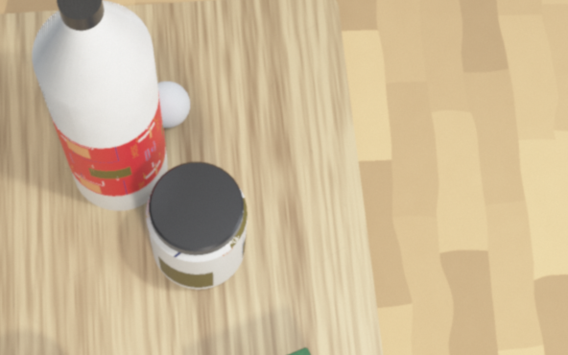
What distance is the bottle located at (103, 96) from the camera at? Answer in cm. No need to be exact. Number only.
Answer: 78
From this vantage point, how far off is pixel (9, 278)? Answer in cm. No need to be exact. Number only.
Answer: 97
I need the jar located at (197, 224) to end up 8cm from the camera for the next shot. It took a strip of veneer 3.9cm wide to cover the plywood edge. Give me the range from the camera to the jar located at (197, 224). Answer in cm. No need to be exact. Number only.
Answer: 88
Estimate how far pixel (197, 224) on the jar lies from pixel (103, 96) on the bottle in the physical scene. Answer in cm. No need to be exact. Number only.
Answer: 15
